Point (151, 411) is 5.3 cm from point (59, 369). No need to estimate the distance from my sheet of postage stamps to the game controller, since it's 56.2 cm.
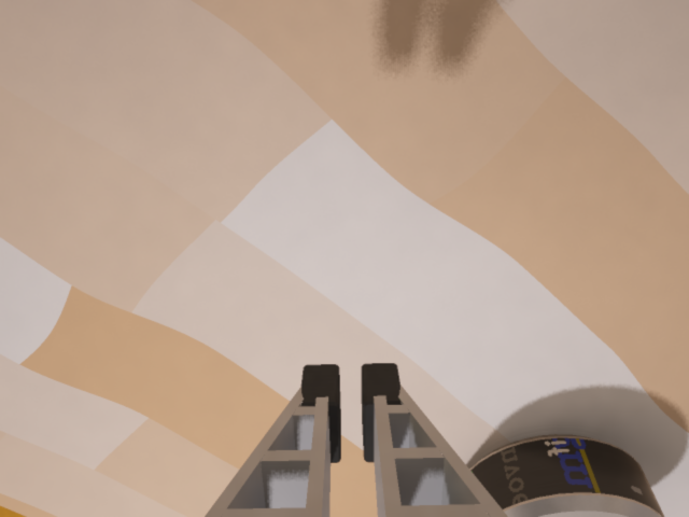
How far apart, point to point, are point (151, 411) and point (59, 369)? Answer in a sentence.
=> It comes to 5.3 cm.
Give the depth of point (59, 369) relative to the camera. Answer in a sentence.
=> It's 28 cm away.
